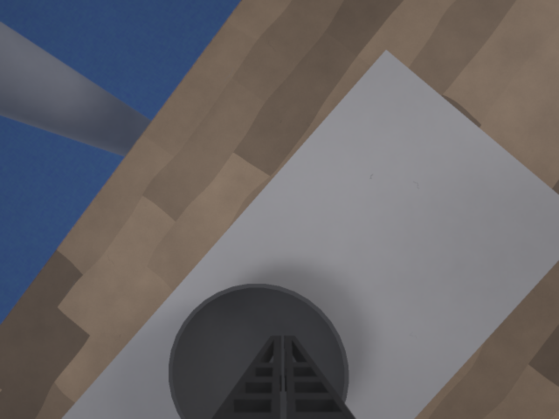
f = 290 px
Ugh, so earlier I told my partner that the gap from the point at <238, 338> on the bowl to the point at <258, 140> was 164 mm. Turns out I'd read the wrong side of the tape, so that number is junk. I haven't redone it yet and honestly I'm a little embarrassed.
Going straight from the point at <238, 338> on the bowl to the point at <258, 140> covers 165 mm.
